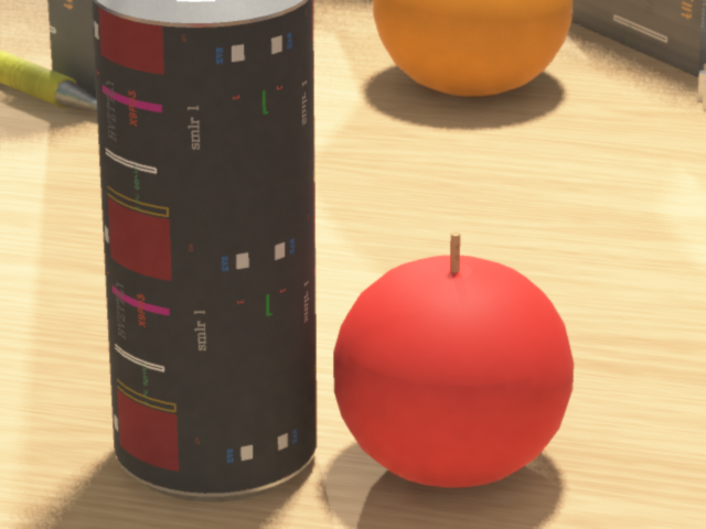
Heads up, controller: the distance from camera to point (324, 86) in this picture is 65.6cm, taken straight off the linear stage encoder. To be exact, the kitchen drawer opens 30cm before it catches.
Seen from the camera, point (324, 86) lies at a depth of 65.6cm.
